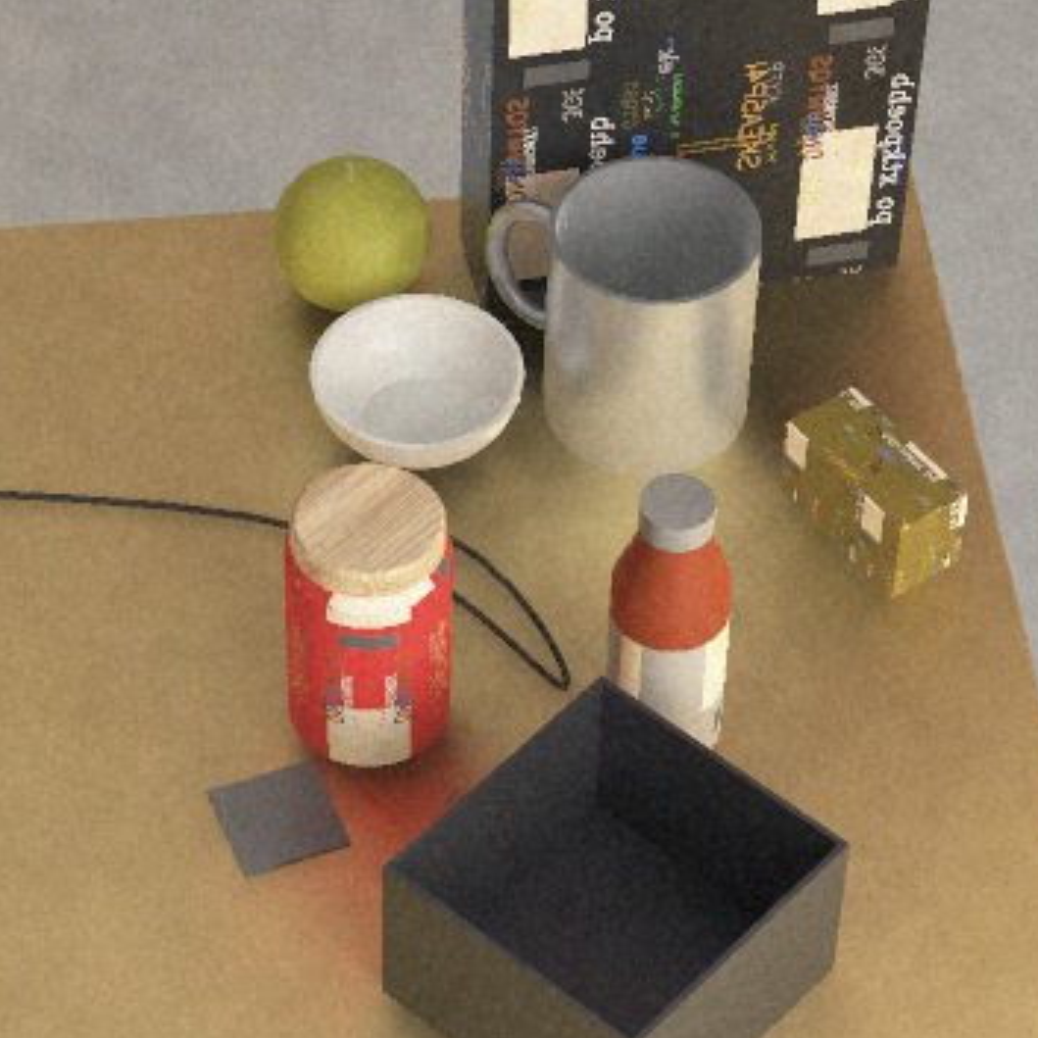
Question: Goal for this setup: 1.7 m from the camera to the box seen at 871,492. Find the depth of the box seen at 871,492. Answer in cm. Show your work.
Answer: Real size ≈ 9.1 cm
Edges: (797, 418), (949, 566)
Size in the image = √((949 − 797)² + (566 − 418)²) = 212 px
Focal length ≈ 4360 px
Depth = focal length × real size ÷ size in the image = 4360 × 9.1 ÷ 212 = 187.2 cm
